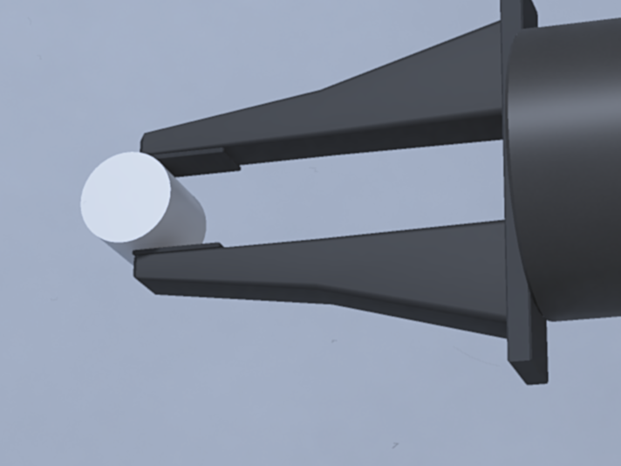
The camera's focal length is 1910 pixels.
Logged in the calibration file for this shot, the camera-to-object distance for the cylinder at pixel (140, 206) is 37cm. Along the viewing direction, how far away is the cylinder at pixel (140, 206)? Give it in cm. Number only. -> 37
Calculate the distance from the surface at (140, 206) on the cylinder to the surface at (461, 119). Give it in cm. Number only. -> 6.4
